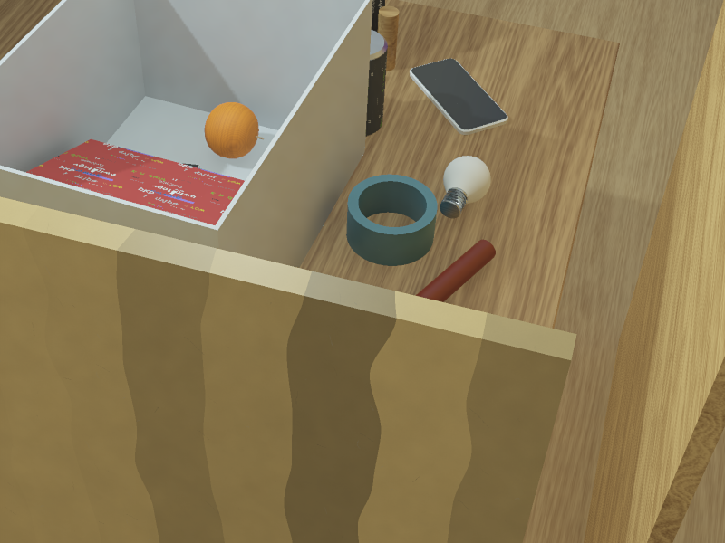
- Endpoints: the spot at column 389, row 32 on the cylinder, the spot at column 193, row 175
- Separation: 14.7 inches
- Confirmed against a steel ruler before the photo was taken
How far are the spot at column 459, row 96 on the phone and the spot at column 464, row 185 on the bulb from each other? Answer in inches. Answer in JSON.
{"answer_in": 8.5}

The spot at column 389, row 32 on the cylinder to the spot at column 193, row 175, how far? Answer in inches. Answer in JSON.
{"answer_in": 14.7}

